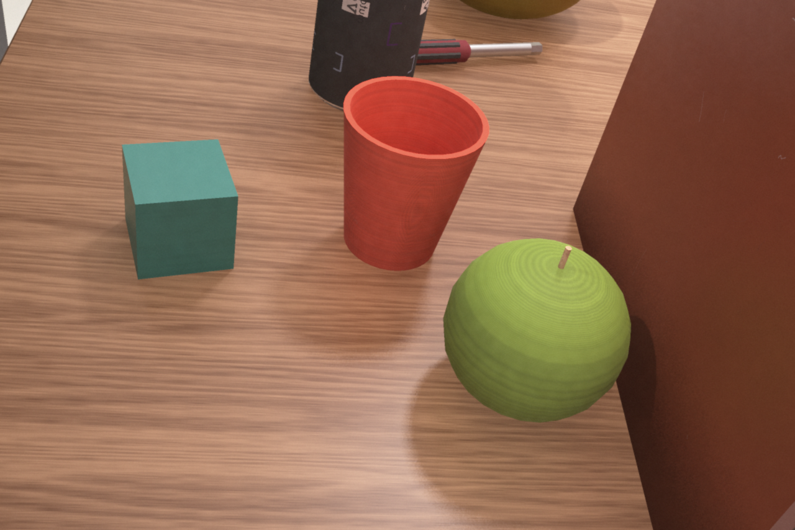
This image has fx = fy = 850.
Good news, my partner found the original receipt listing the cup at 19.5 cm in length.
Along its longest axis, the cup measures 19.5 cm.
